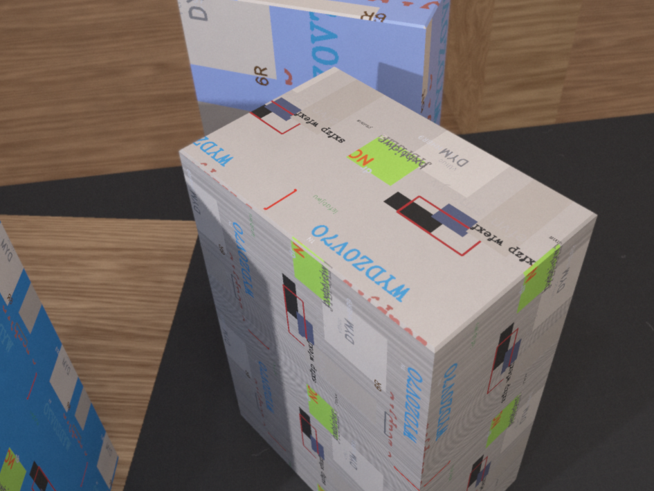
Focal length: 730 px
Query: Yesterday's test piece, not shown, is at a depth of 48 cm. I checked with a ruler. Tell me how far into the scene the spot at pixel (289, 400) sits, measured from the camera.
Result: 27.2 cm
